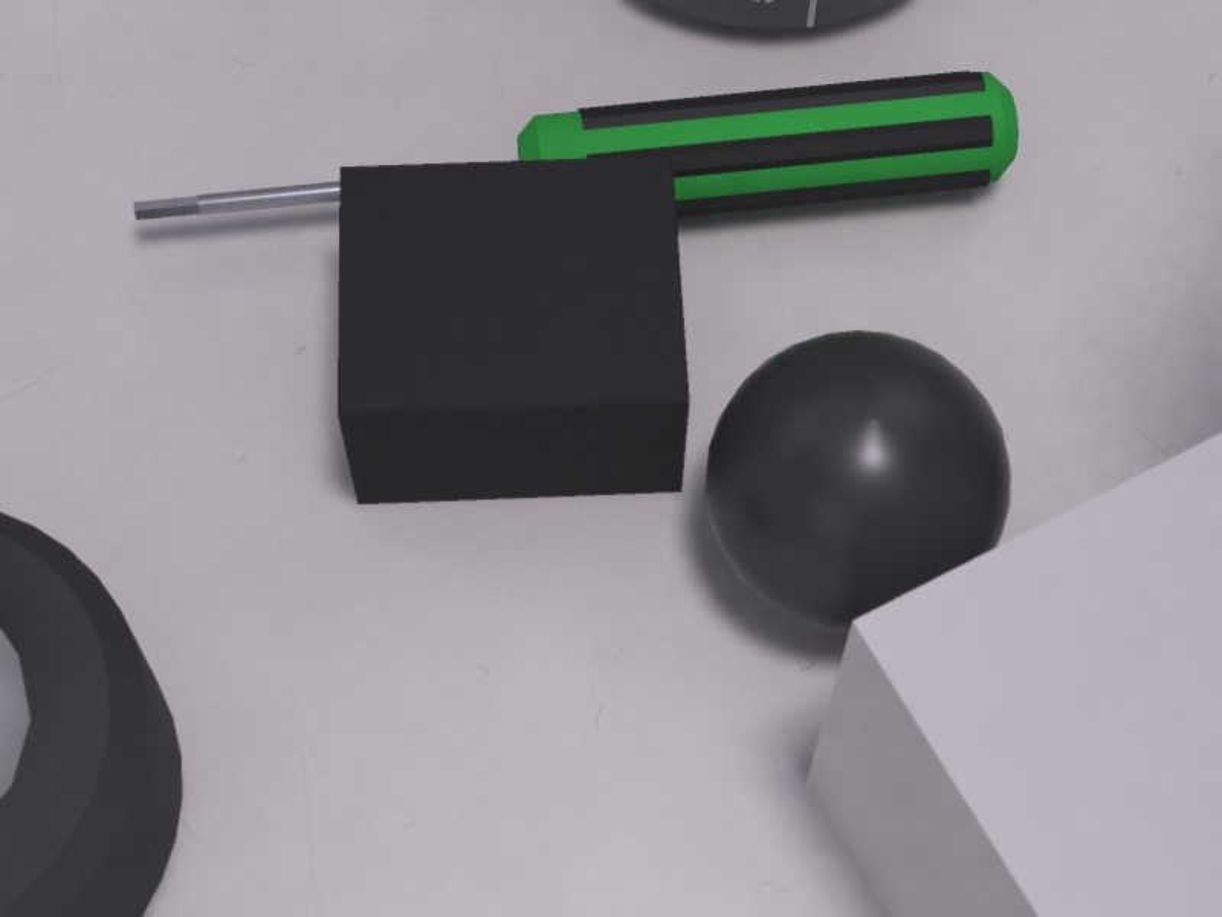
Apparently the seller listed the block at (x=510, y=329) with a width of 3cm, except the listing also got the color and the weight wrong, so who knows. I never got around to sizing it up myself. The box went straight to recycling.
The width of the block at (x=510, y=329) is 5cm.
